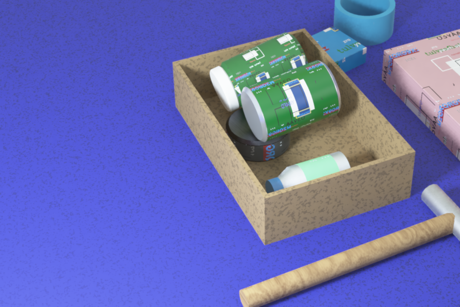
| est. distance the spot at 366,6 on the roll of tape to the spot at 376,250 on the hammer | 21.2 inches |
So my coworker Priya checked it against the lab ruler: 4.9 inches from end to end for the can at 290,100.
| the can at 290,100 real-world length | 4.9 inches |
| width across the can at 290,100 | 2.9 inches |
